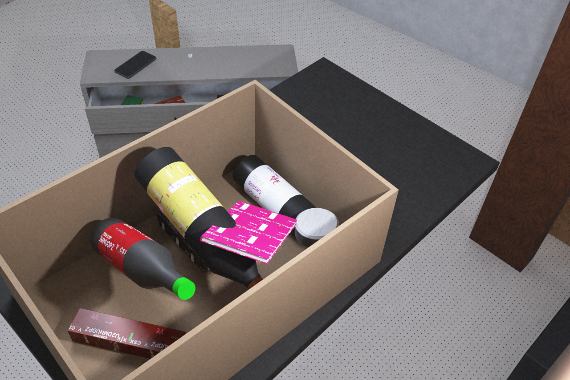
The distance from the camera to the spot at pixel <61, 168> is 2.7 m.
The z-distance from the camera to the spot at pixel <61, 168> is 2.7 m.
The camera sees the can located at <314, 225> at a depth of 1.172 m.
